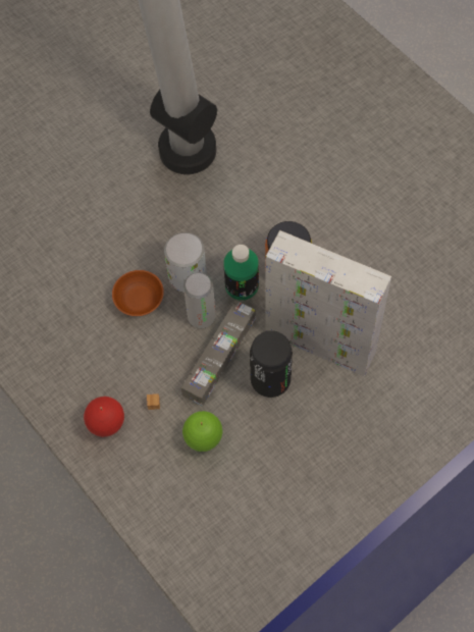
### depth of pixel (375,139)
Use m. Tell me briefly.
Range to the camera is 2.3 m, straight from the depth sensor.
Depth: 2.3 m.

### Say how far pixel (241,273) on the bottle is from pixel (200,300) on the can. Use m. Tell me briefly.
Straight line: 0.1 m.

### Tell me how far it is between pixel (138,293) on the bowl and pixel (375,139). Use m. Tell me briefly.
0.59 m

